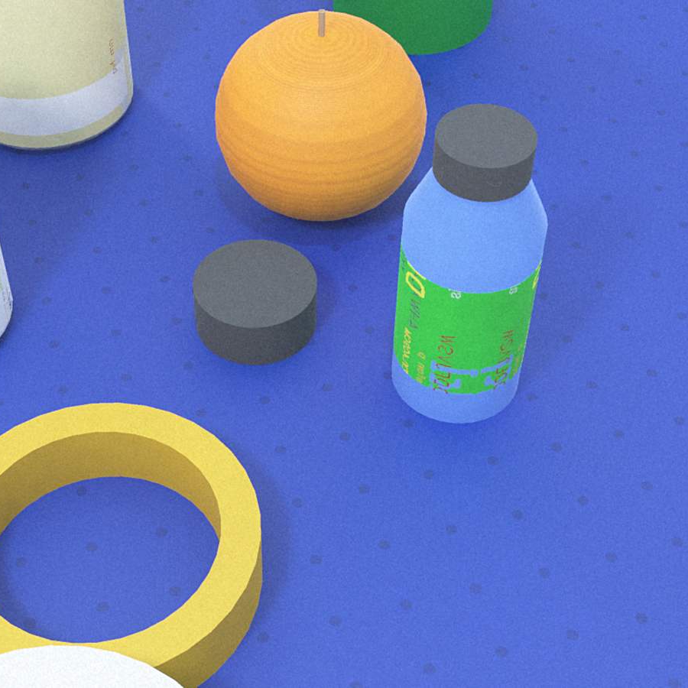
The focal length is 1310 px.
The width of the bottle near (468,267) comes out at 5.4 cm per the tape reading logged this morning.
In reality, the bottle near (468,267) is 5.4 cm wide.
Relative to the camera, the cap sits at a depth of 57.9 cm.
